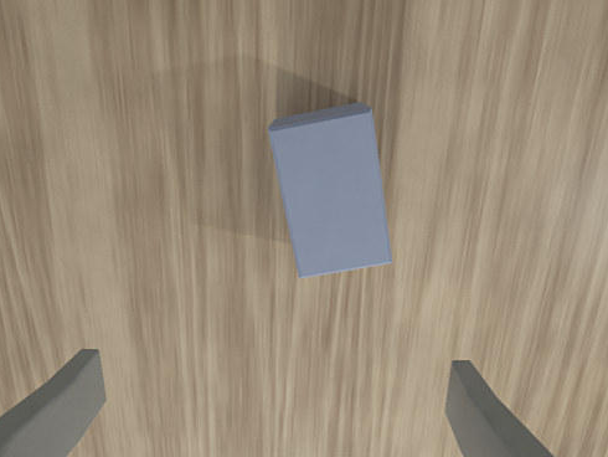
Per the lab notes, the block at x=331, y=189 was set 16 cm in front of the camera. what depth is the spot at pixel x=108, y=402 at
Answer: Depth: 23.1 cm.
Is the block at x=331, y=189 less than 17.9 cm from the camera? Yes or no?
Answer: yes
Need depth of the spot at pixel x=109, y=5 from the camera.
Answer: That's 17.6 cm.
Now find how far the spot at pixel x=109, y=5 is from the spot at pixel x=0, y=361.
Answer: 17 cm
